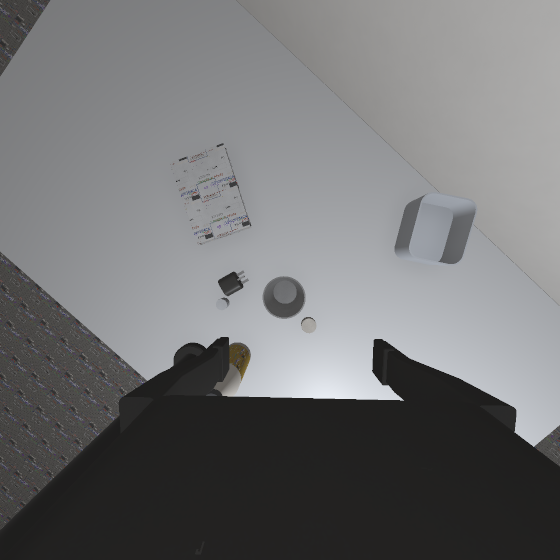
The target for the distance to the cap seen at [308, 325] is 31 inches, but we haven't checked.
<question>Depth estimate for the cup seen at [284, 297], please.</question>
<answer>21 inches</answer>
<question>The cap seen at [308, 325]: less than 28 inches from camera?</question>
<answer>yes</answer>
